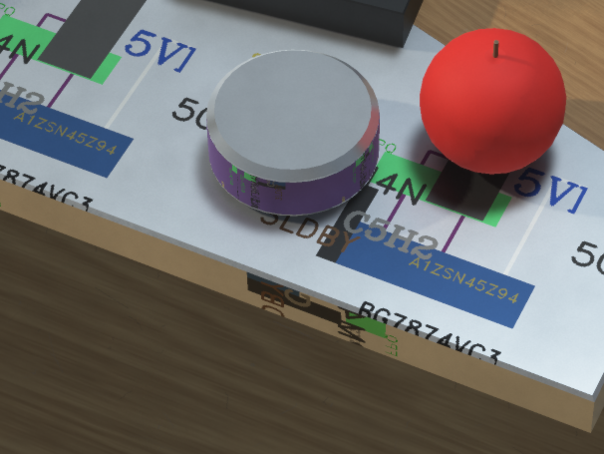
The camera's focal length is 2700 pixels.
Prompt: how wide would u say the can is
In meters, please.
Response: 0.08 m

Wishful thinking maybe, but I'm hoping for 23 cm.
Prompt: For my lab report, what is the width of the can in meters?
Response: 0.08 m

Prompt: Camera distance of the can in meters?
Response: 1.32 m

